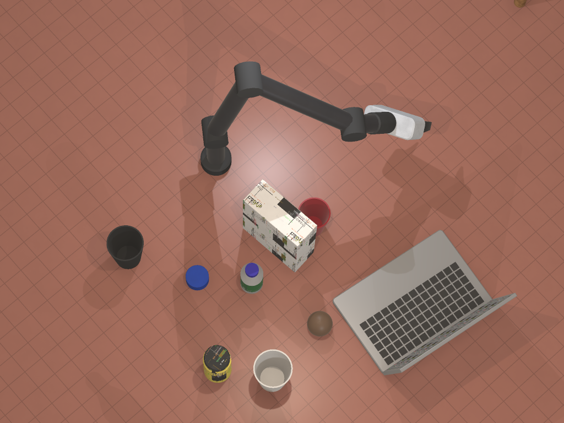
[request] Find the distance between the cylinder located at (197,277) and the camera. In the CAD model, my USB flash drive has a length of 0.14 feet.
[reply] Approx. 12.7 feet
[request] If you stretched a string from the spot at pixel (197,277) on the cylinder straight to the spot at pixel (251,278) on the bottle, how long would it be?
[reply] Approx. 0.5 feet
